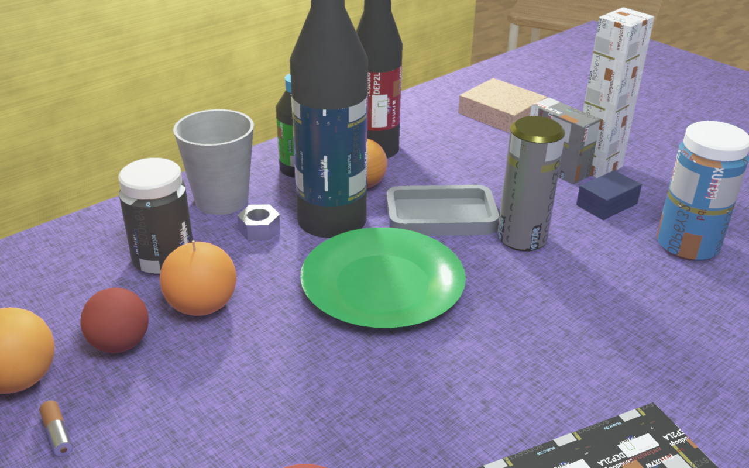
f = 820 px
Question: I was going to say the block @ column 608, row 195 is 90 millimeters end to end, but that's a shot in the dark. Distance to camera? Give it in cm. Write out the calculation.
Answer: True span ≈ 7.0 cm
Opposite edges: (580, 207), (637, 182)
Span in pixels = √((637 − 580)² + (207 − 182)²) = 62 px
Distance from the camera = focal length × true span ÷ span in pixels = 820 × 7.0 ÷ 62 = 92.6 cm
